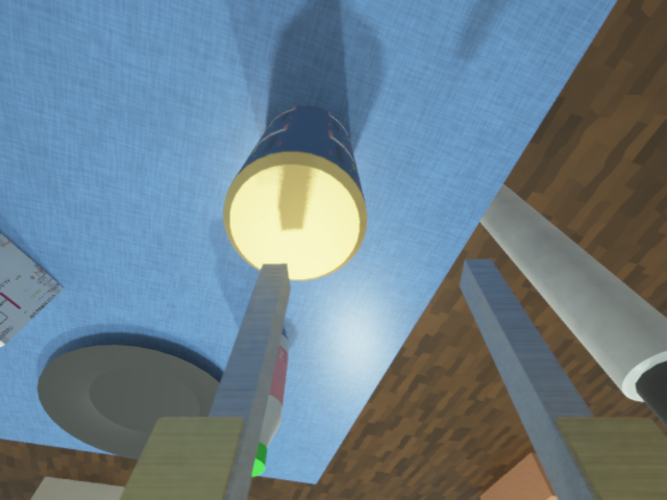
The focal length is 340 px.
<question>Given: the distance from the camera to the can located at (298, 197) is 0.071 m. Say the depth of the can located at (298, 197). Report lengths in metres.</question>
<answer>0.071 m</answer>
